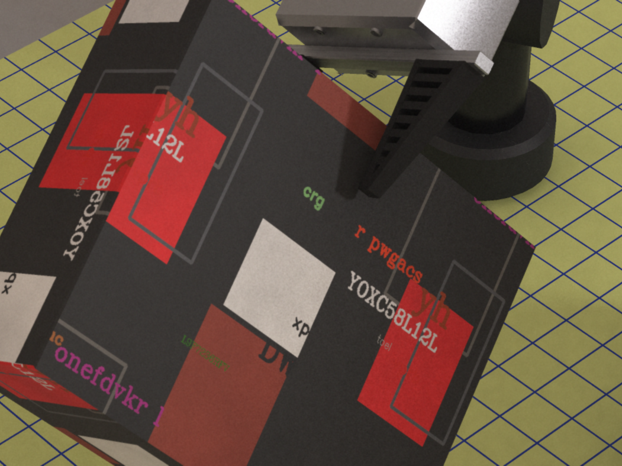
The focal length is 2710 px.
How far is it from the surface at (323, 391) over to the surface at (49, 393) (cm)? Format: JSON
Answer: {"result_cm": 11.5}
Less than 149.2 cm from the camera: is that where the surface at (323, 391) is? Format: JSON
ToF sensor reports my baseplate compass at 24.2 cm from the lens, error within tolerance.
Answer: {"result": true}
